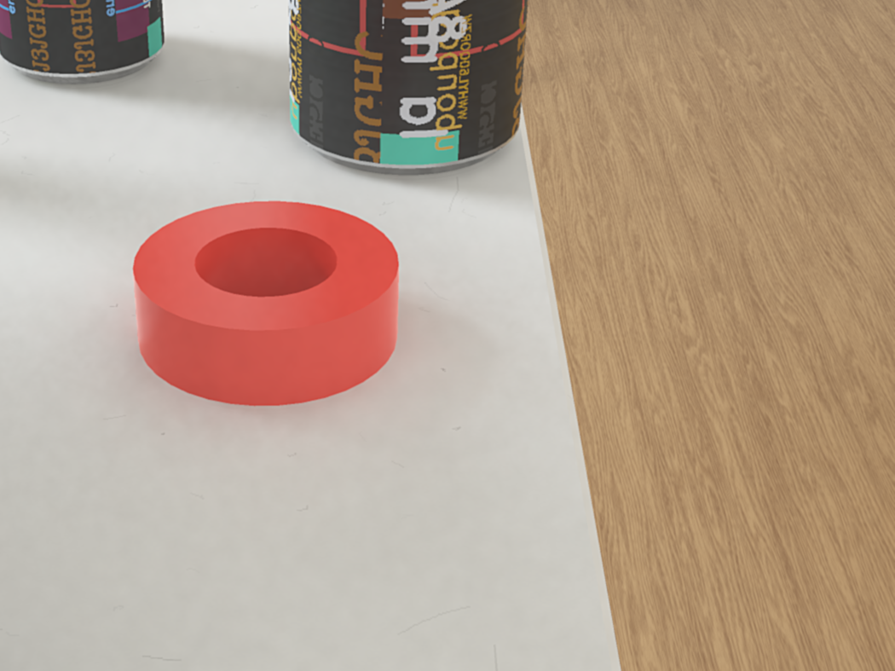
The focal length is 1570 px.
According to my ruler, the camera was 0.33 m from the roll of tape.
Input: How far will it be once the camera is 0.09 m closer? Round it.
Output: 0.24 m
